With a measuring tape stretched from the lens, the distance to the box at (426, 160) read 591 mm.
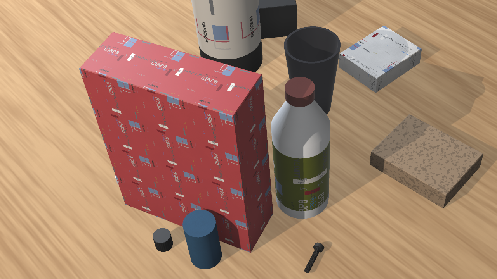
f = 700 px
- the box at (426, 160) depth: 591 mm.
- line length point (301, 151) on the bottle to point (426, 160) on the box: 132 mm.
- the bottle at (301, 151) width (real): 43 mm.
